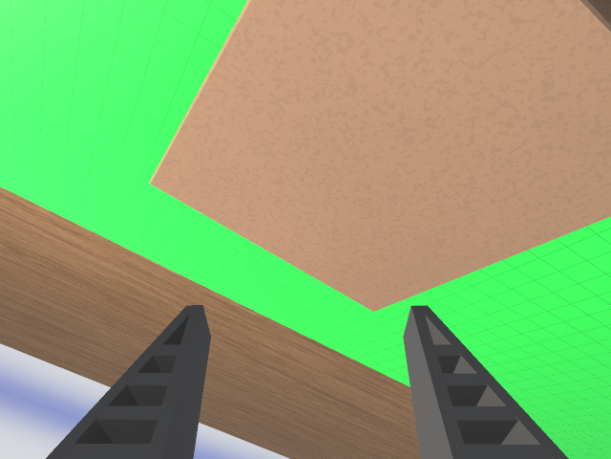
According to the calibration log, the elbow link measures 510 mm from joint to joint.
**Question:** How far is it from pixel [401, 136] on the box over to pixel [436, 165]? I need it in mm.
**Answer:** ~17 mm

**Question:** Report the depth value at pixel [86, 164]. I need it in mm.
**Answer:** ~242 mm

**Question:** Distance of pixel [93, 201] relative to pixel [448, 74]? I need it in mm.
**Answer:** ~224 mm

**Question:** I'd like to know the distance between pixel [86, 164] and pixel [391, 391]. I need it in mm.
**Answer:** ~2304 mm

